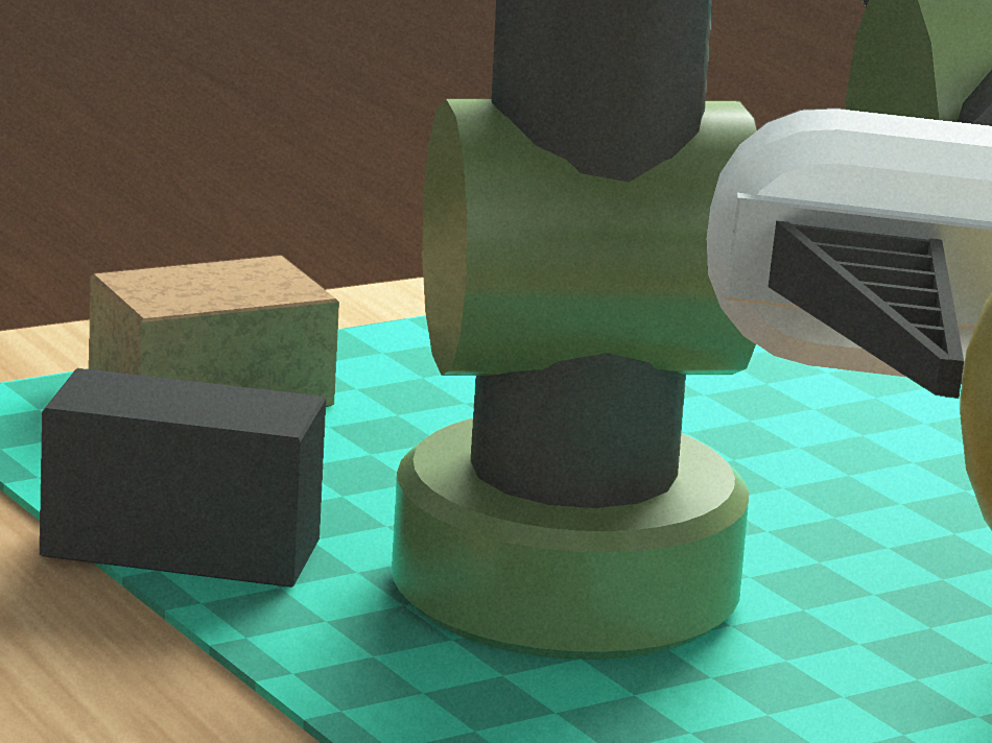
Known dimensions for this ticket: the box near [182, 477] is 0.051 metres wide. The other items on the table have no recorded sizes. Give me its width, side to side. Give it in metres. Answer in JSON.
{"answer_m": 0.051}

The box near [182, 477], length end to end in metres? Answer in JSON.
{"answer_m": 0.074}

